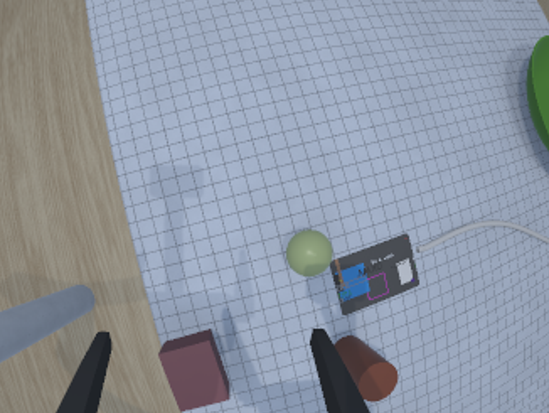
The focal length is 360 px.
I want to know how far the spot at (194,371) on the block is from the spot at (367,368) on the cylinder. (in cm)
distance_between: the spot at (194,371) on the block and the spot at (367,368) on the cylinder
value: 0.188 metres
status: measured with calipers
It comes to 18.8 cm.
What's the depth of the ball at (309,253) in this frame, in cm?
38.7 cm from the camera.
